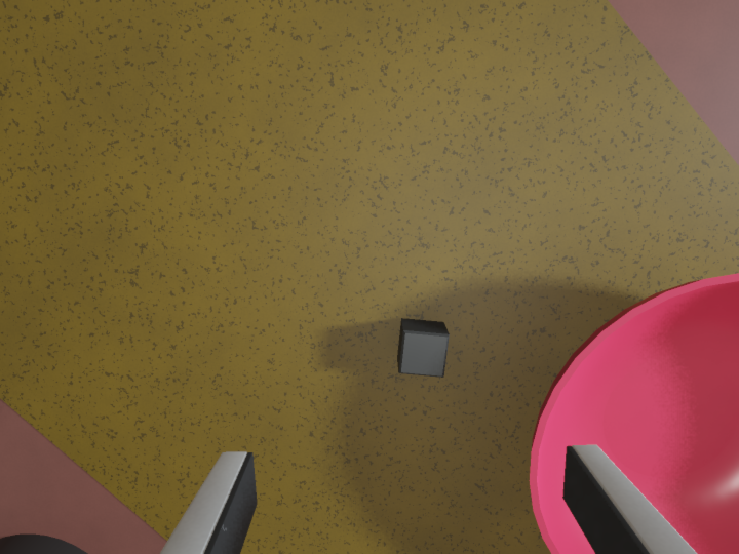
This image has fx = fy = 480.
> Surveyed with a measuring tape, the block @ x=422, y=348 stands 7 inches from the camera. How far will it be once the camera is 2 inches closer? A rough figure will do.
5 inches.
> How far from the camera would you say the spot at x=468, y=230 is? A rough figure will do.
About 7 inches.
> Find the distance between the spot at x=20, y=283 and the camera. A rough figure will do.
About 8 inches.
